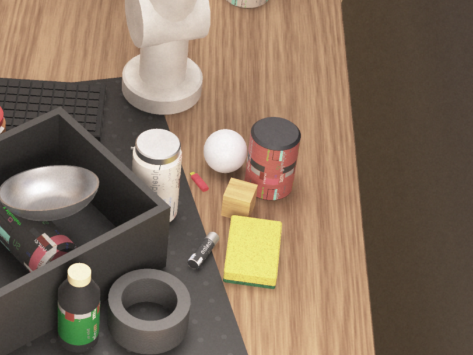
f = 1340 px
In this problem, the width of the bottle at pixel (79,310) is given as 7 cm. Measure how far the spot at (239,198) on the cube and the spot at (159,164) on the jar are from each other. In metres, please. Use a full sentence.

Measured point to point, the spot at (239,198) on the cube and the spot at (159,164) on the jar are 0.19 m apart.

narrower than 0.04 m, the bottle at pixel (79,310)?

no

